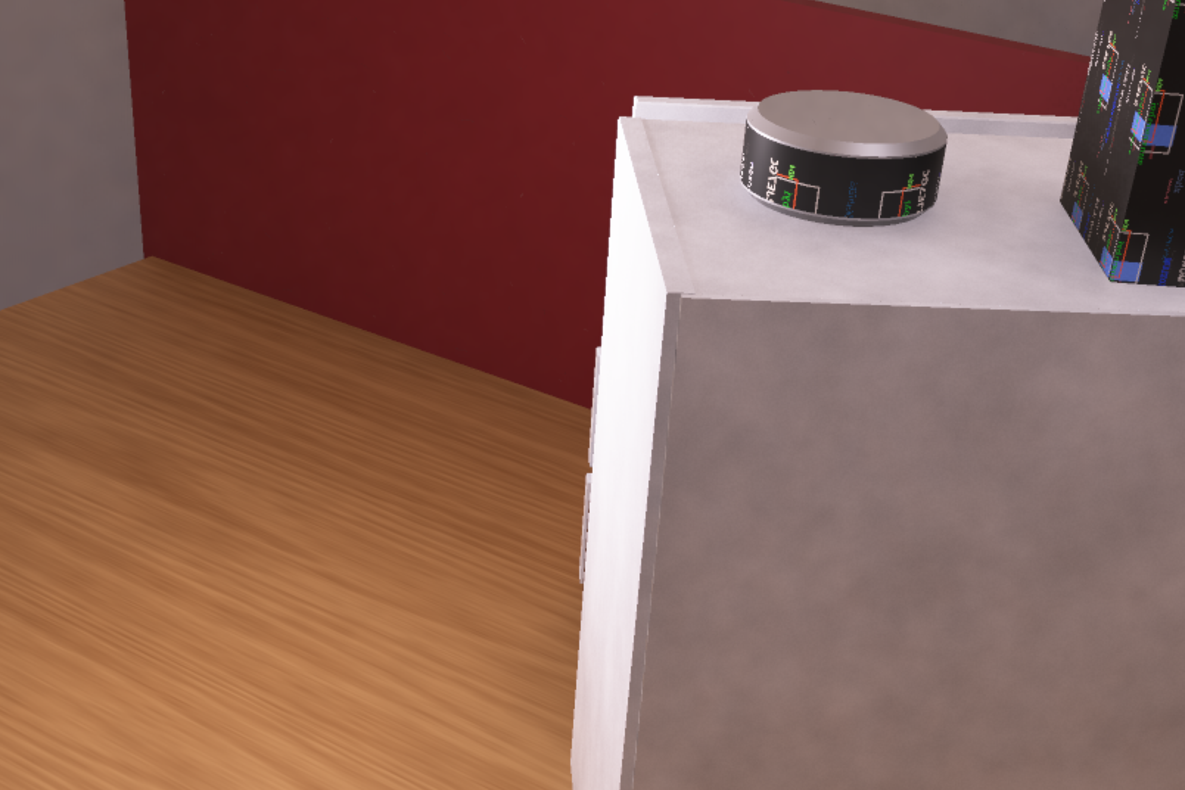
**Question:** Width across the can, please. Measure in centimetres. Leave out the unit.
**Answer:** 8.2

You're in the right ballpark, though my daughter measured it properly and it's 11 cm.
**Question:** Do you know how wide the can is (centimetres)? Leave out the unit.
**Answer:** 11

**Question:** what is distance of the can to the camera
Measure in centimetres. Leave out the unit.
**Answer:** 90.2

